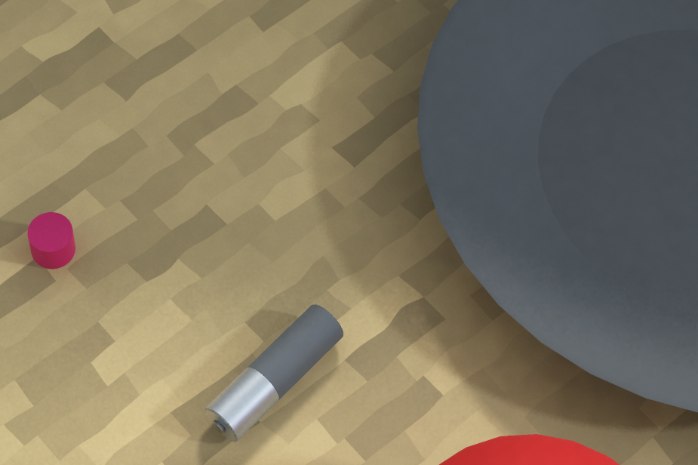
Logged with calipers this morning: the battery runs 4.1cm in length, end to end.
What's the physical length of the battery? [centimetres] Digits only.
4.1
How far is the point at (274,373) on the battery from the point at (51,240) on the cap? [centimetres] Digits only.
6.8
